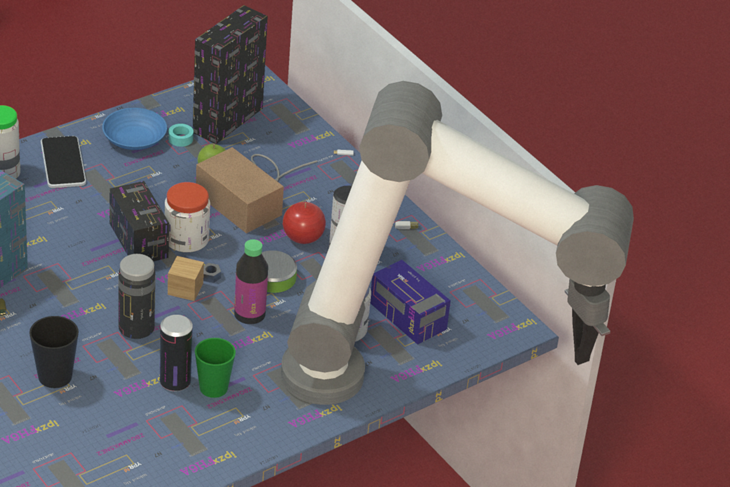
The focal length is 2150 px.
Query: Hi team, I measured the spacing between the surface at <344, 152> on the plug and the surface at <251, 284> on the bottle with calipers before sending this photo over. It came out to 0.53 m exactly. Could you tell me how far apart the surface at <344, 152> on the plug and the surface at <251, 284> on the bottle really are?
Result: It comes to 0.53 m.
